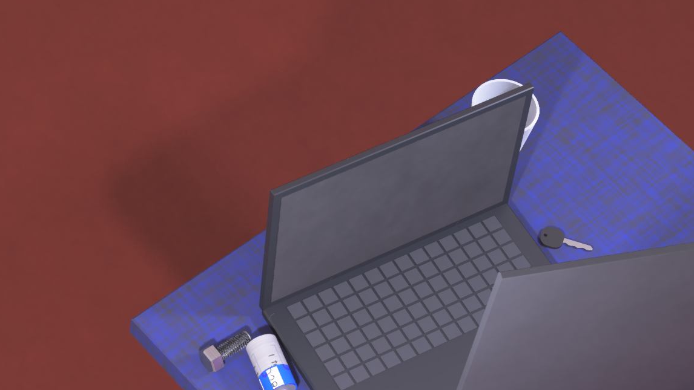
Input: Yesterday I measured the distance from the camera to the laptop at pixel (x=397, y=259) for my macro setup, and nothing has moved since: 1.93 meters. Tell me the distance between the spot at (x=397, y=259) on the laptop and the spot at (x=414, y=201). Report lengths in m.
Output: 0.07
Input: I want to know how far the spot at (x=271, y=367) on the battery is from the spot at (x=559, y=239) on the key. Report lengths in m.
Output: 0.31
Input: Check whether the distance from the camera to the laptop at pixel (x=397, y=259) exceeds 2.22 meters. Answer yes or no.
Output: no
